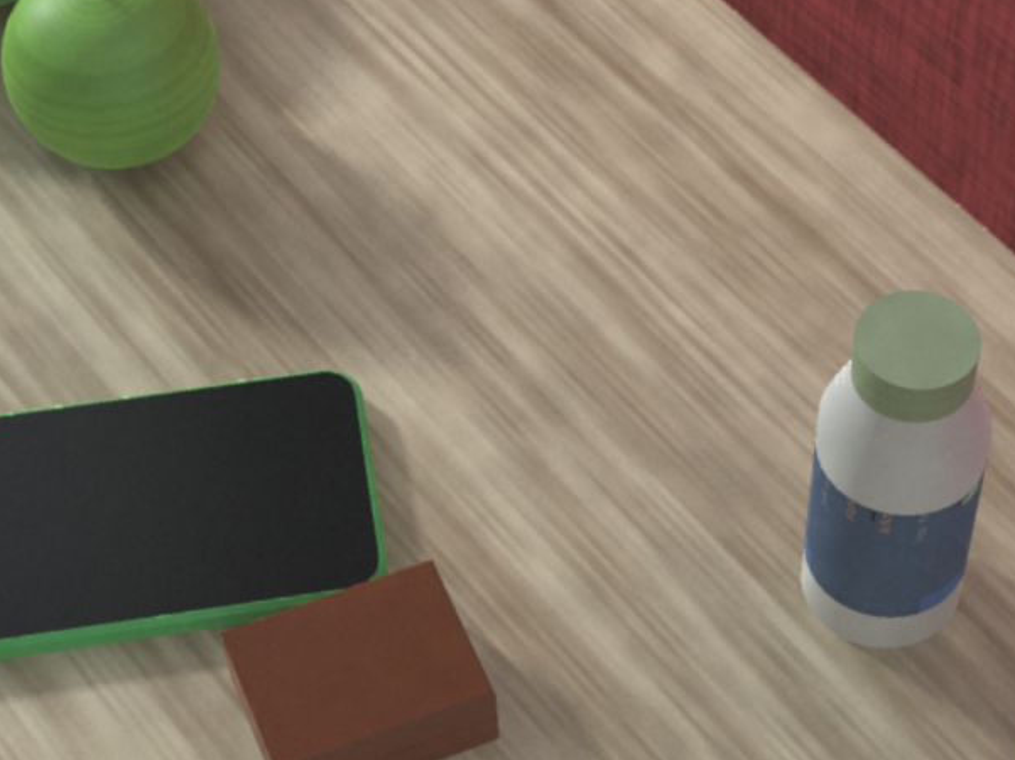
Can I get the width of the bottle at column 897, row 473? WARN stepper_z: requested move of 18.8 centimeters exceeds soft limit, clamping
4.1 centimeters wide.
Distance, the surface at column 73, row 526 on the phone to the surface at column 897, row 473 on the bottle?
22.7 centimeters or so.
